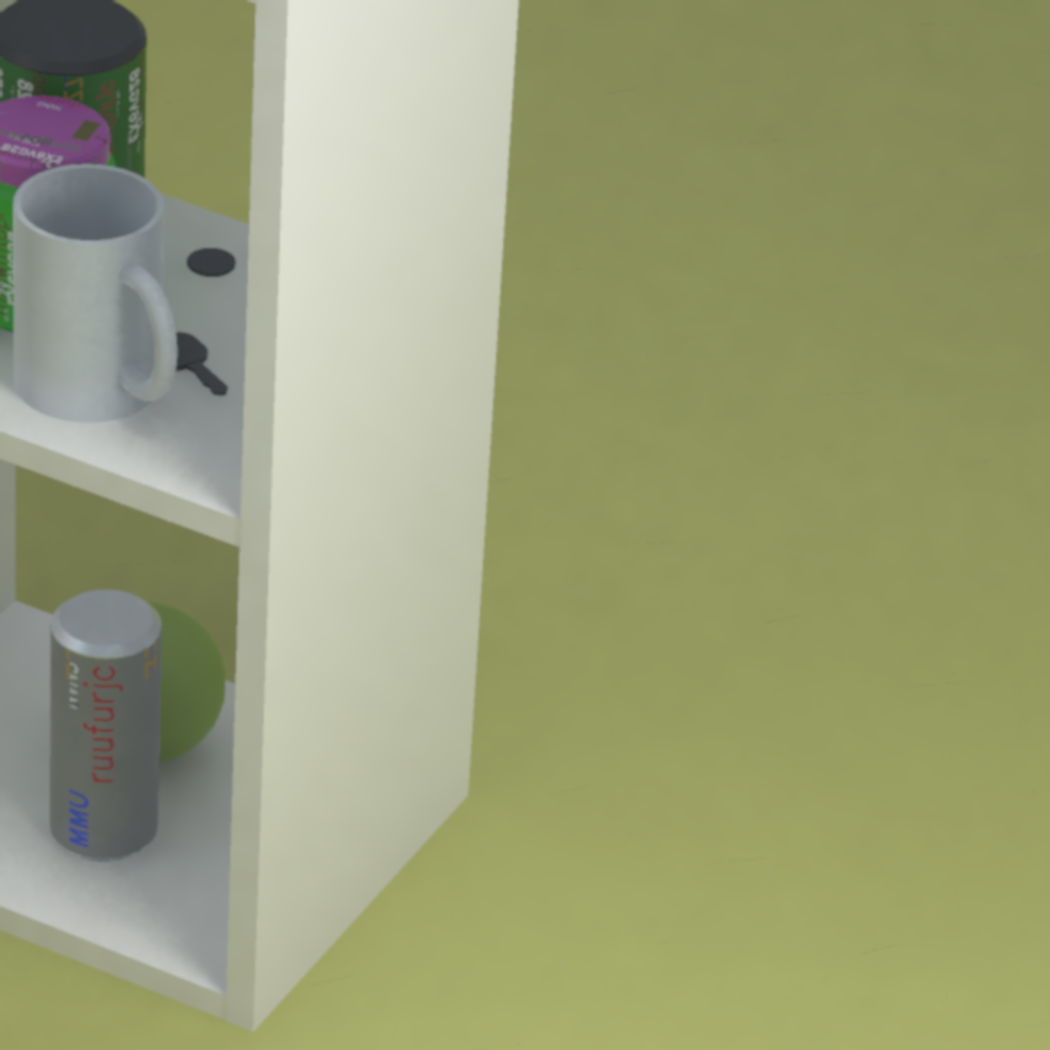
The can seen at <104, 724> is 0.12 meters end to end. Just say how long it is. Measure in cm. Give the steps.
True size = 12.0 cm (given)
Answer: 12.0 cm
